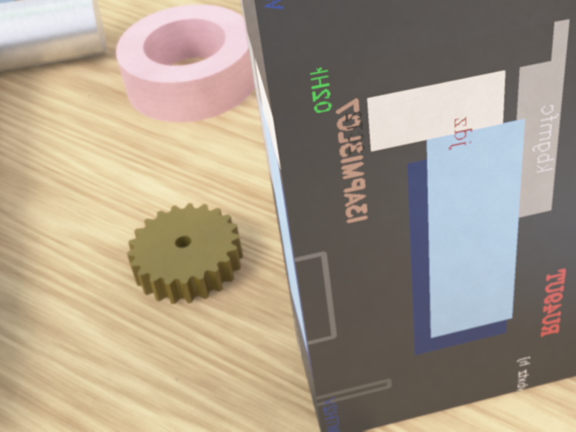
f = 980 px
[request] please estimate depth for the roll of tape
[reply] 36.1 centimeters
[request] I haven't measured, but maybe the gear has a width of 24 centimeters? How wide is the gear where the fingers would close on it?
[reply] 3.5 centimeters
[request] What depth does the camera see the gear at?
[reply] 30.8 centimeters
